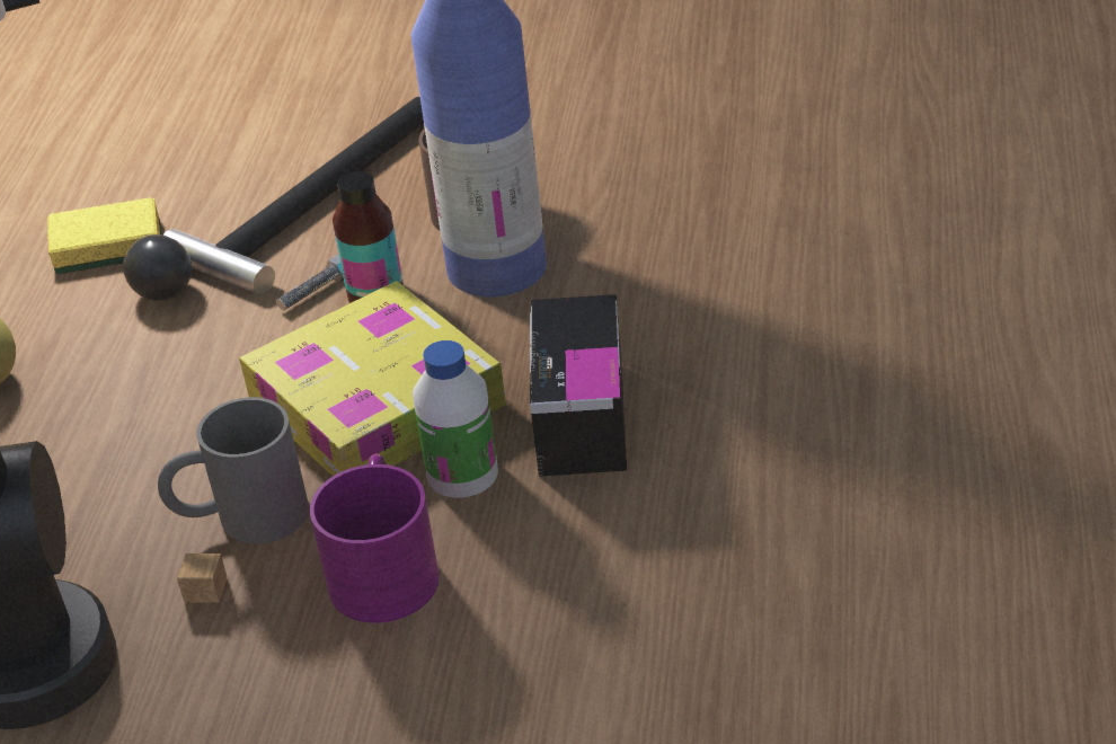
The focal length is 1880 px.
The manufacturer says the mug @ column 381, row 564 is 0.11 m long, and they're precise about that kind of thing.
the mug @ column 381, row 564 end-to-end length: 0.11 m
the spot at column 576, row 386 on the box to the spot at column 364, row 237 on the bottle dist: 0.26 m
